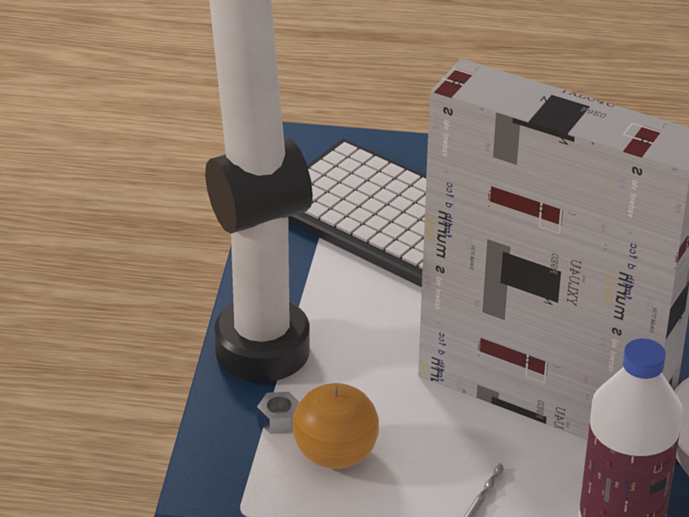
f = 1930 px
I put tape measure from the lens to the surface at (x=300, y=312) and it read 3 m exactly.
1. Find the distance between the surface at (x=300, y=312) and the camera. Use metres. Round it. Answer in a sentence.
Measured from the camera, the surface at (x=300, y=312) is 3 m away.
